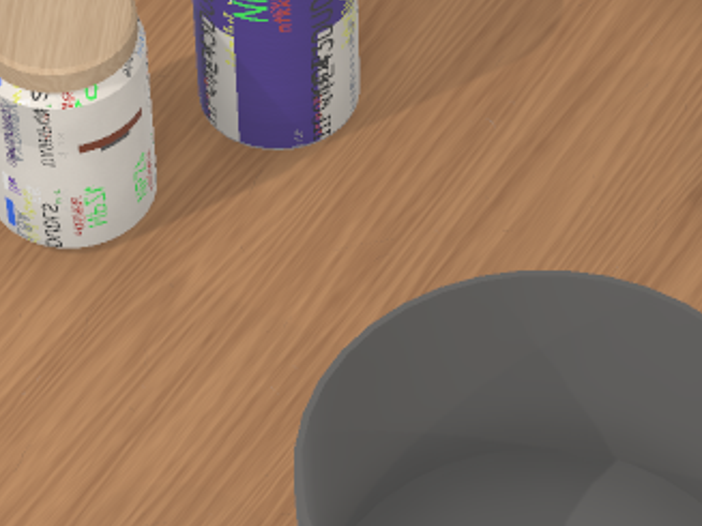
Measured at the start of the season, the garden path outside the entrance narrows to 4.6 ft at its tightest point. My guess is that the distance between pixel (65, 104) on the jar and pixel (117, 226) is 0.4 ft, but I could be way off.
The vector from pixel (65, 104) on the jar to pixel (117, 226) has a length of 0.3 ft.
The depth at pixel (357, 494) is 5.5 ft.
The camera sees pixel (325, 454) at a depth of 5.3 ft.
